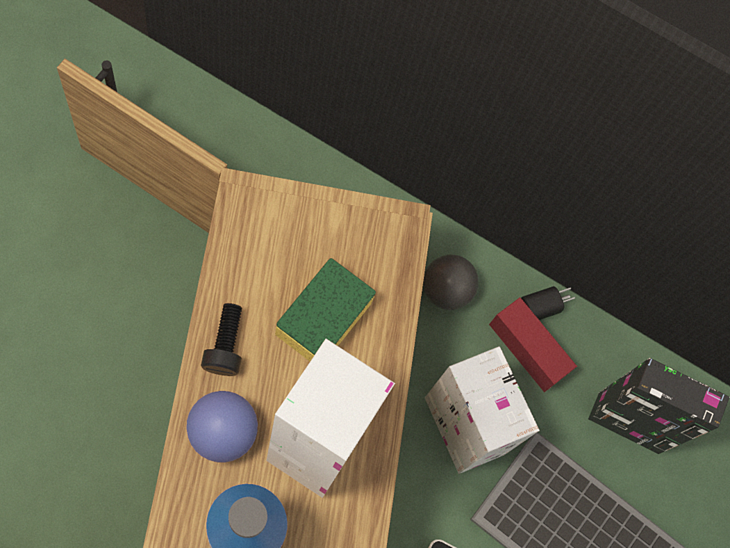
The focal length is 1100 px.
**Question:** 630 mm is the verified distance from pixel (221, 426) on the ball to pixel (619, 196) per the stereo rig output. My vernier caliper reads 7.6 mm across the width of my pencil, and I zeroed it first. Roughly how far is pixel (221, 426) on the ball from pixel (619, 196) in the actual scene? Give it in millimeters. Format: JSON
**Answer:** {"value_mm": 630}

